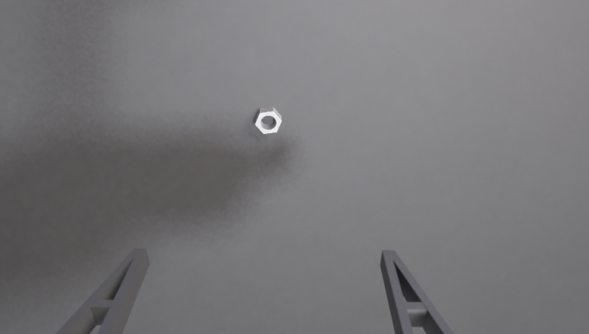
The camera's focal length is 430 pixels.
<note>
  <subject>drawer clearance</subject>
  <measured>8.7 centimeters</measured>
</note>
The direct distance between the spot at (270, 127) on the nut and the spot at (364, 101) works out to 5 centimeters.
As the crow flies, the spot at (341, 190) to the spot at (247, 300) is 12 centimeters.
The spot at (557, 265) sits 32 centimeters from the camera.
